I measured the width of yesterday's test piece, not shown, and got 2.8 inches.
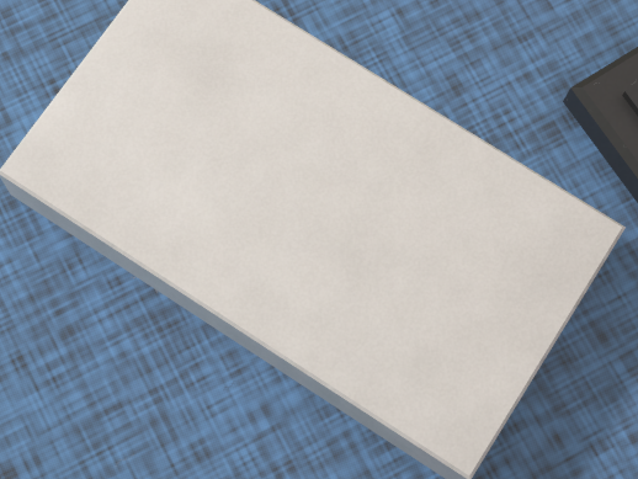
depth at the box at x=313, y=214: 13.3 inches
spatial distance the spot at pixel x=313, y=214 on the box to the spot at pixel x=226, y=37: 2.1 inches
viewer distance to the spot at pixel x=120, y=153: 13.5 inches
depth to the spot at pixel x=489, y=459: 13.5 inches
